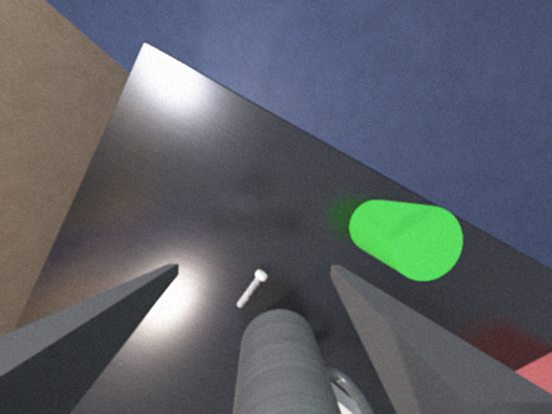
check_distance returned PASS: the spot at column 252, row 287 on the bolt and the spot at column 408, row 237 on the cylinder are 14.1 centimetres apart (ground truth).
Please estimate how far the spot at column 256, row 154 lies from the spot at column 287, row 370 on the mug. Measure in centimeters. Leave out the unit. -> 17.5
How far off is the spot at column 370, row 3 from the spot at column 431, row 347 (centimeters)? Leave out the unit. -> 114.3
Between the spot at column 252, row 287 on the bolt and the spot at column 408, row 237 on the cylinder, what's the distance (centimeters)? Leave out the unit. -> 14.1
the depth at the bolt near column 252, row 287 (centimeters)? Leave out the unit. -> 20.3
